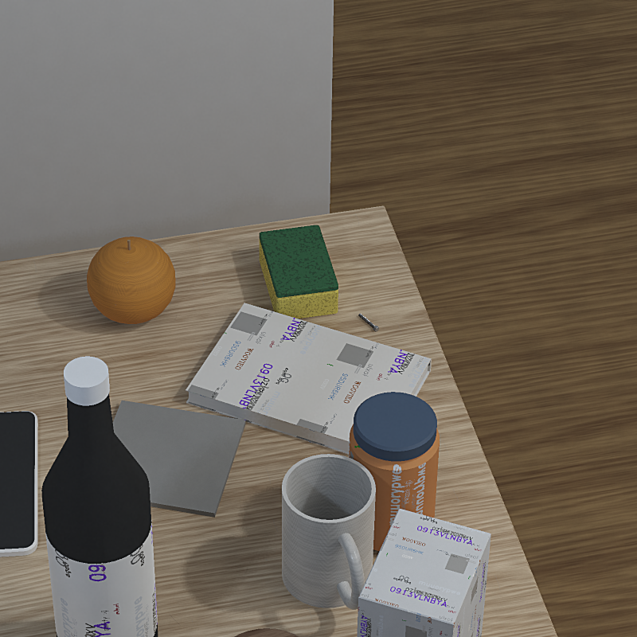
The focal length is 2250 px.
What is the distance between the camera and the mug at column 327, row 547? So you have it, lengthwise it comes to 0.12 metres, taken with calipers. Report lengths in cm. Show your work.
Actual span = 12.0 cm (as stated)
Opposite edges: (323, 606), (330, 454)
Span in the image = √((330 - 323)² + (606 - 454)²) = 152 px
Distance from the camera = focal length × actual span / span in the image = 2250 × 12.0 / 152 = 177.6 cm
